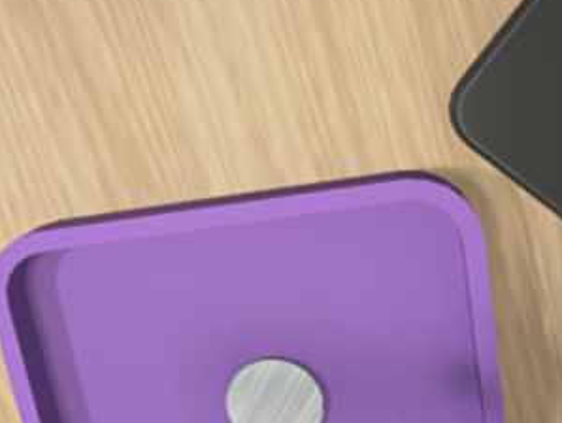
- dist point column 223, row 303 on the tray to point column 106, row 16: 0.07m.
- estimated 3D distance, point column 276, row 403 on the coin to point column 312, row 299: 0.03m.
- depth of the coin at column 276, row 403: 0.18m.
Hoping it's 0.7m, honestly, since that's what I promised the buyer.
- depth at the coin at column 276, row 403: 0.18m.
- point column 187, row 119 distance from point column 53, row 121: 0.03m.
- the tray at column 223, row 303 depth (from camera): 0.18m.
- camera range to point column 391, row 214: 0.17m.
